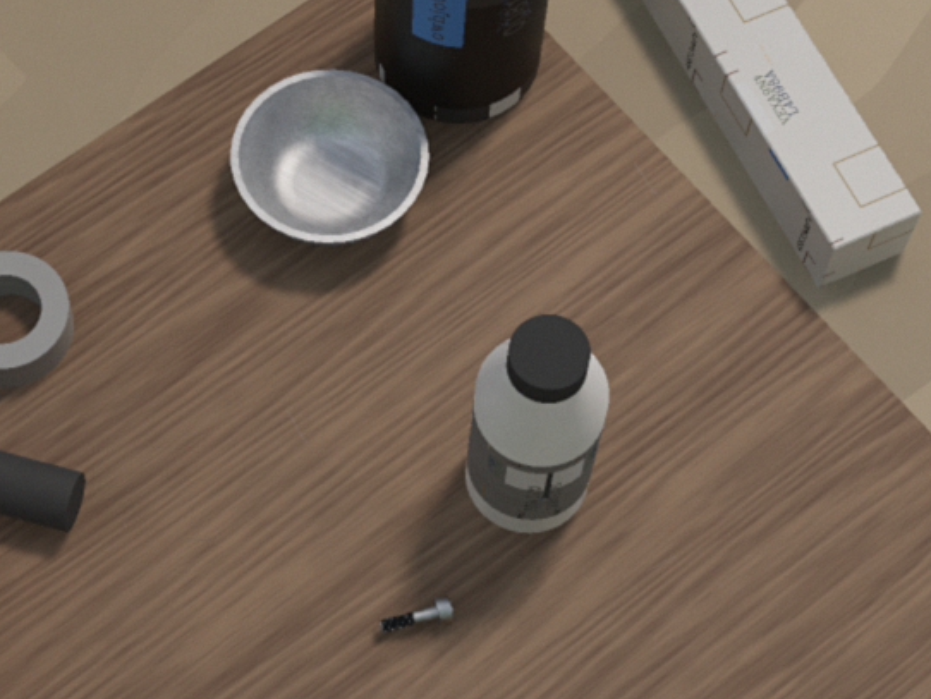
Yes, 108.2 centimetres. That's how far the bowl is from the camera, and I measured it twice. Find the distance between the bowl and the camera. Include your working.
Depth = 108.2 cm (given)
There's nothing to calculate: the depth is 108.2 cm.
